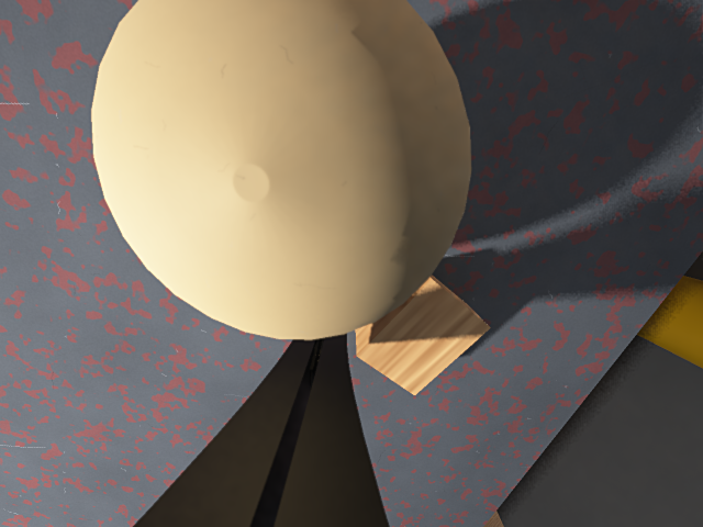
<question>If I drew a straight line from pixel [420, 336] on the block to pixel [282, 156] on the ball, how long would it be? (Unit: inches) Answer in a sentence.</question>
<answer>They're about 3.1 inches apart.</answer>
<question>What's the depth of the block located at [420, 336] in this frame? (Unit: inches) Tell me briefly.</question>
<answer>3.4 inches from the camera.</answer>
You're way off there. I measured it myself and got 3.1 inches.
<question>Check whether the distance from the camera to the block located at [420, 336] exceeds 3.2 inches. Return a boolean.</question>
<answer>false</answer>
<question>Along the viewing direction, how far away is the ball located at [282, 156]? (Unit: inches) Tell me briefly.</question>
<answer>0.8 inches from the camera.</answer>
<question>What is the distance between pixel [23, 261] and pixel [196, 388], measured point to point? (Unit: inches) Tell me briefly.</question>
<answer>Straight line: 3 inches.</answer>
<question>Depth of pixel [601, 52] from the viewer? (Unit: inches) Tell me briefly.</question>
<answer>Depth: 2.7 inches.</answer>
